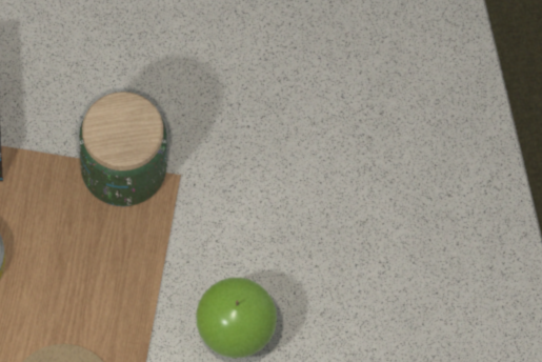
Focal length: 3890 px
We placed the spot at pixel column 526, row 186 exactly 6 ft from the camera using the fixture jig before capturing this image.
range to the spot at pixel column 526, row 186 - 6 ft
